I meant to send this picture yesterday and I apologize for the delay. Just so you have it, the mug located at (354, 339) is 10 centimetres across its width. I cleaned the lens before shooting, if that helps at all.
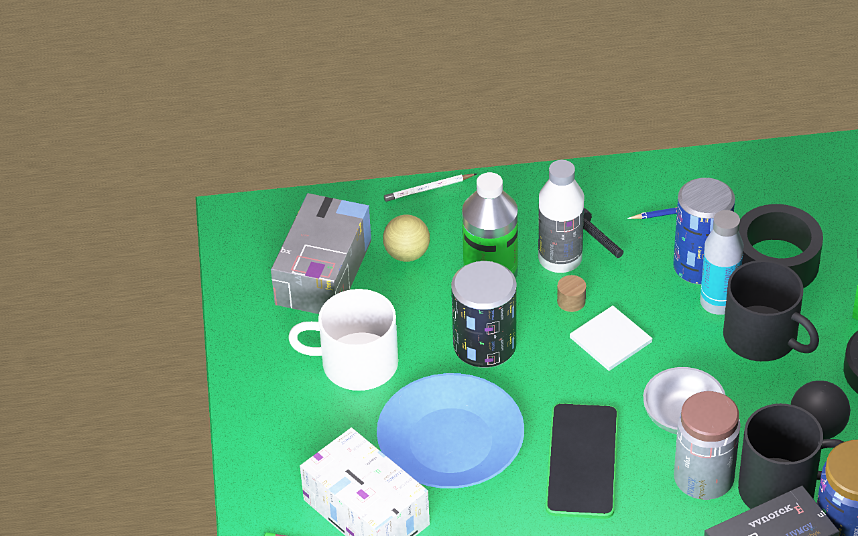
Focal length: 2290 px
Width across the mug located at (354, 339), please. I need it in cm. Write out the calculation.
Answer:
Actual size = 10.0 cm (your figure)
So the width is 10.0 cm.
